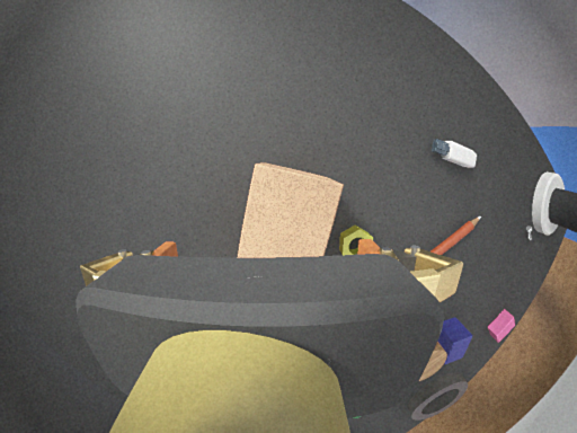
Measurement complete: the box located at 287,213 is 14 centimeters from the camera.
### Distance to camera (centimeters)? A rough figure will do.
14

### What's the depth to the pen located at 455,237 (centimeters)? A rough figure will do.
20

